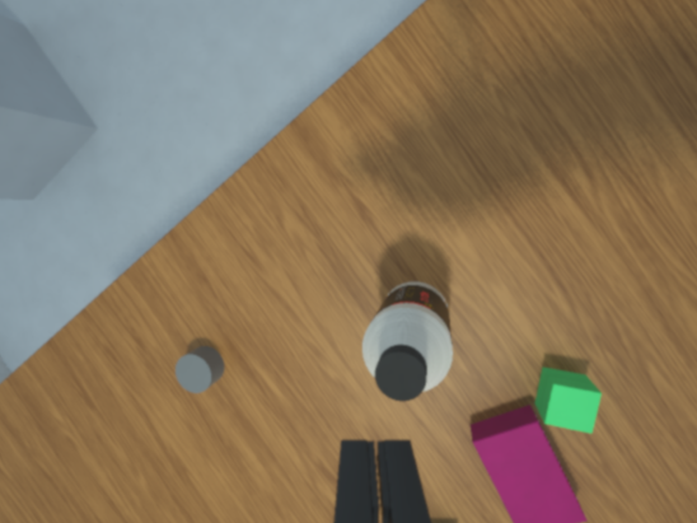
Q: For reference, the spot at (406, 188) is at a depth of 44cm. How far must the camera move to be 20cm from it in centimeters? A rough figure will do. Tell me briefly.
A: Going by the figure you gave, it's 24cm.
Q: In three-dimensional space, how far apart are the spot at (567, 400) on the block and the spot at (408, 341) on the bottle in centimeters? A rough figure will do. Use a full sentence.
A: The direct distance between the spot at (567, 400) on the block and the spot at (408, 341) on the bottle works out to 20cm.
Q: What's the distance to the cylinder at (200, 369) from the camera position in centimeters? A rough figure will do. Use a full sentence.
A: The range from the camera to the cylinder at (200, 369) is 50cm.
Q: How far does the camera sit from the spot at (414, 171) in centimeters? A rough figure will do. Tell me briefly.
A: Measured from the camera, the spot at (414, 171) is 44cm away.
